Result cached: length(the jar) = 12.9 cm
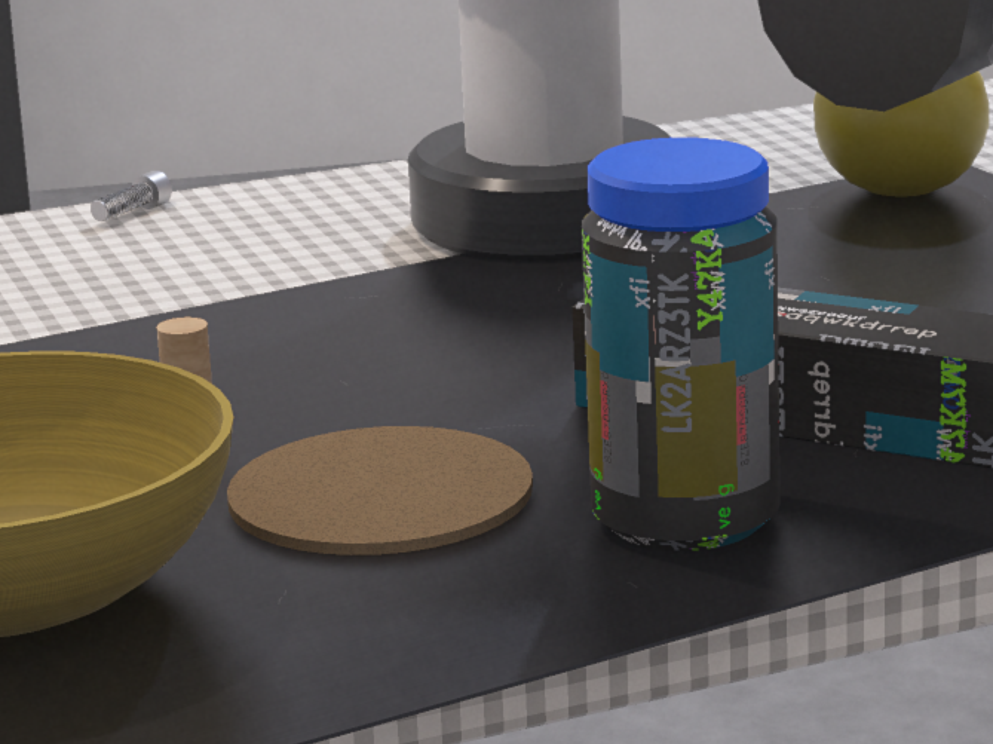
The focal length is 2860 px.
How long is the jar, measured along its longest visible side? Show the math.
Real size = 12.9 cm, as given
There's nothing to calculate: the length is 12.9 cm.
